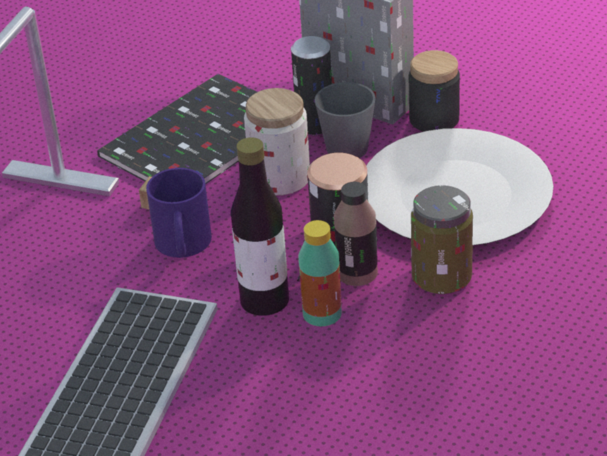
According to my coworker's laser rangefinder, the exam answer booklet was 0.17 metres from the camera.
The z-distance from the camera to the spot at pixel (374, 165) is 2.04 metres.
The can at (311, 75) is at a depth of 2.06 metres.
